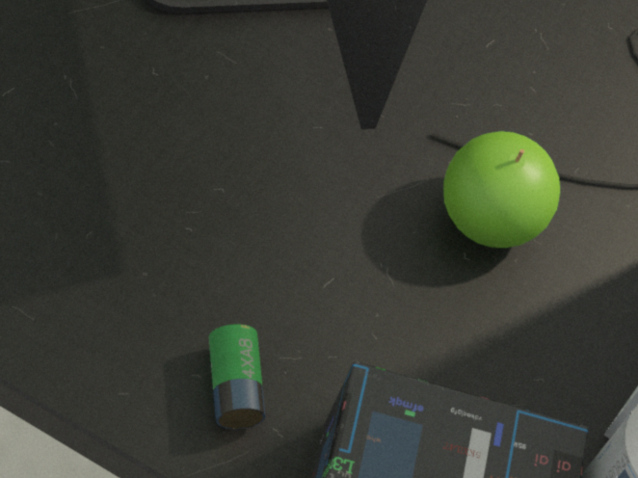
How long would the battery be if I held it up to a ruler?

Approximately 2.2 inches.

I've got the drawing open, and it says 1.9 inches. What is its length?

1.9 inches.

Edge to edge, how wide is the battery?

Approximately 0.9 inches.

